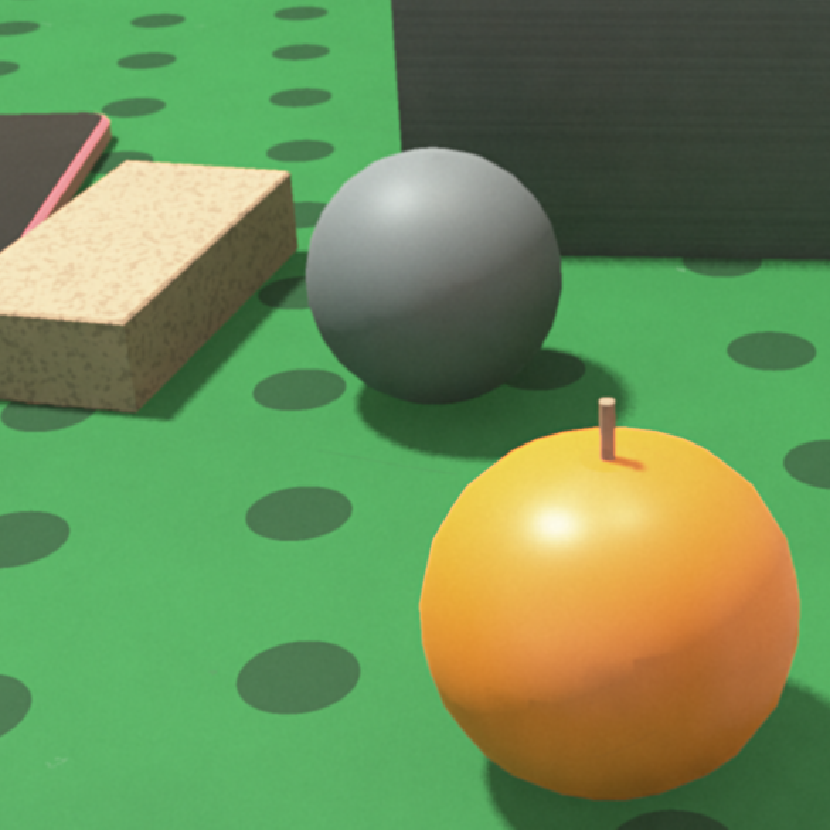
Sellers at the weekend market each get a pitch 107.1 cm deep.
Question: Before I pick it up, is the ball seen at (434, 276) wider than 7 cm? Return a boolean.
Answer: False

